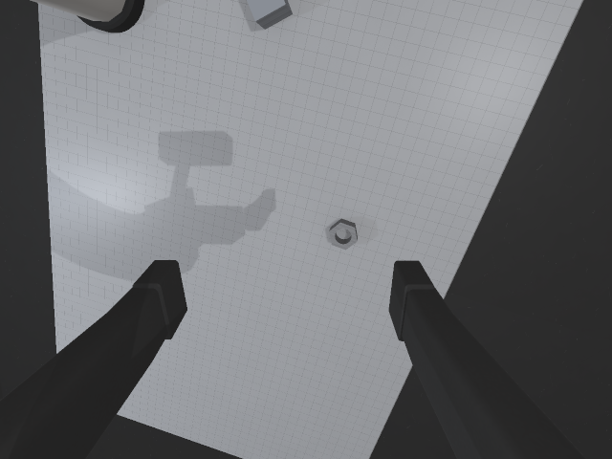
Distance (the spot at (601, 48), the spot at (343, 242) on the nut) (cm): 101.4
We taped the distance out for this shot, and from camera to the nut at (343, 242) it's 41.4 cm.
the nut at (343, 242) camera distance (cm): 41.4
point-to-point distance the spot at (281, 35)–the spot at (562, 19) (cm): 27.7
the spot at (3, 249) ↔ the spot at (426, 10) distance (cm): 190.1
